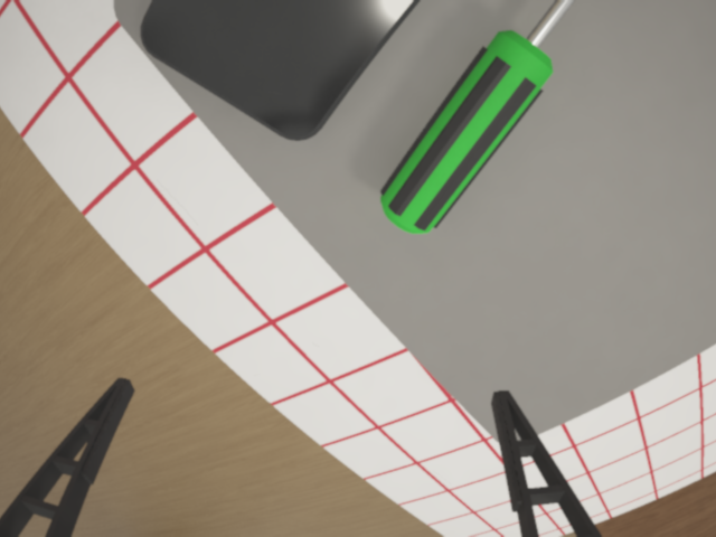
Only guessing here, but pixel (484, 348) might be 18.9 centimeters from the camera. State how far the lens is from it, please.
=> Looks like 22.3 centimeters.
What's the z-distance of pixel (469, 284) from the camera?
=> Around 20.1 centimeters.
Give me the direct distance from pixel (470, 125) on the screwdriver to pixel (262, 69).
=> Estimated: 7.1 centimeters.
